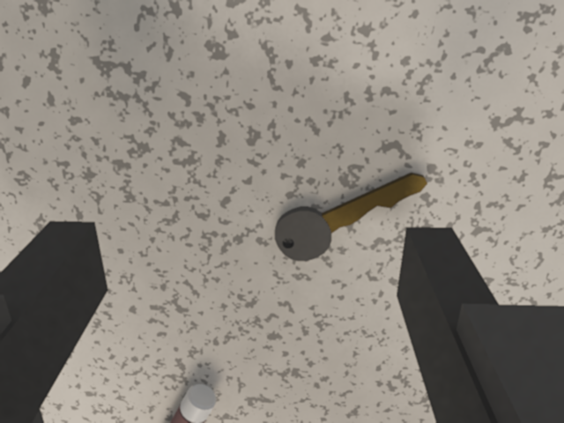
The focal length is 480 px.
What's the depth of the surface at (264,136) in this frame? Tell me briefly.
I'd say 147 mm.
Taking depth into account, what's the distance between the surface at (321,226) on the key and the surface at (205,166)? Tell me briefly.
I'd say 42 mm.
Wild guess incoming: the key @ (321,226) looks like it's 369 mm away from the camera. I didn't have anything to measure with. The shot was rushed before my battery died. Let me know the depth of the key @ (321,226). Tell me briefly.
That's 156 mm.
